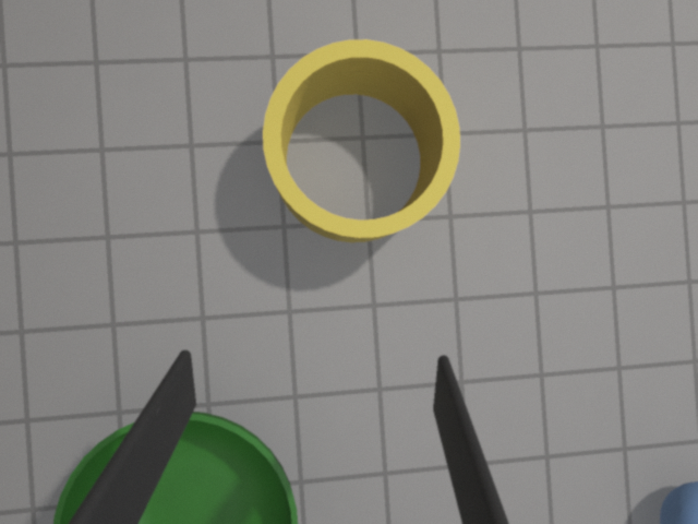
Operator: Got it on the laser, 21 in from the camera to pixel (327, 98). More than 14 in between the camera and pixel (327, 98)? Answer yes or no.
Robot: yes
